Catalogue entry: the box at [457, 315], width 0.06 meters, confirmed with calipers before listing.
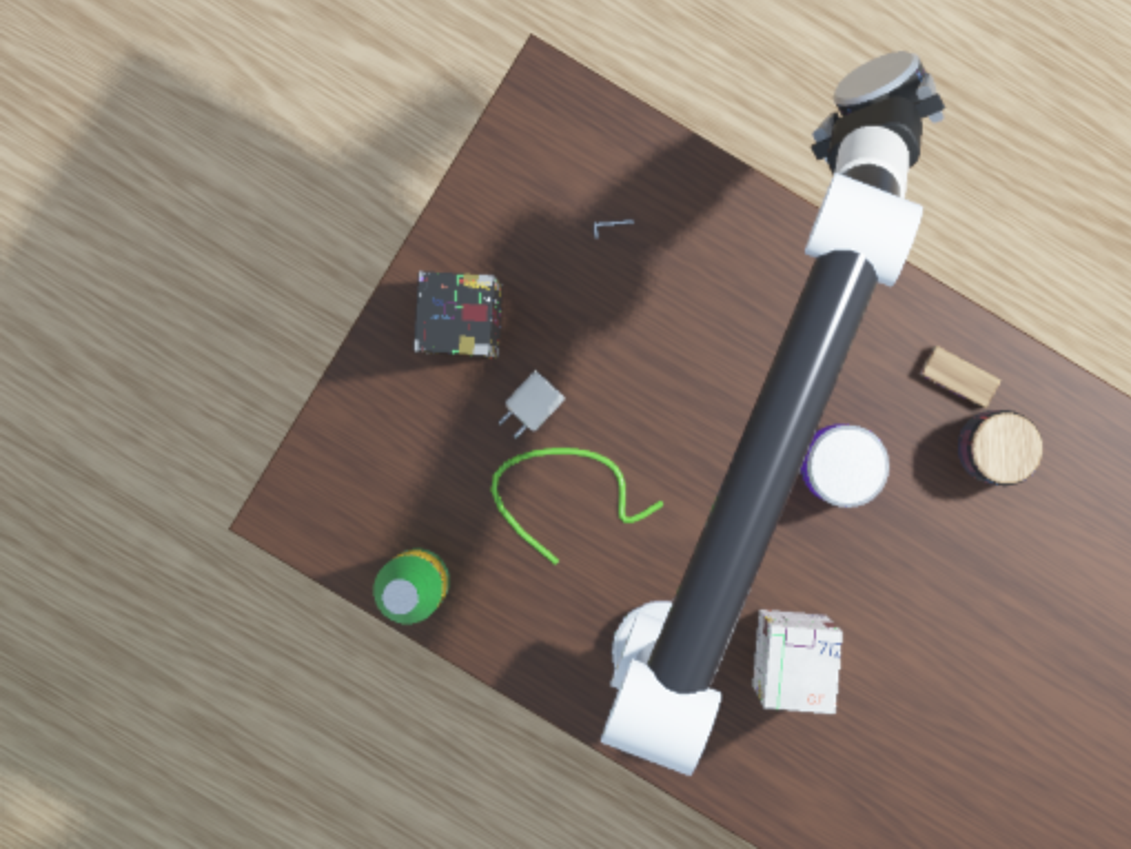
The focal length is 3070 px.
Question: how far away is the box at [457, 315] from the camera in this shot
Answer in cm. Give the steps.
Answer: Real span ≈ 6.0 cm (from the question)
Opposite edges: (418, 312), (500, 317)
Span in pixels = √((500 − 418)² + (317 − 312)²) = 82 px
Distance from the camera = focal length × real span / span in pixels = 3070 × 6.0 / 82 = 224.6 cm
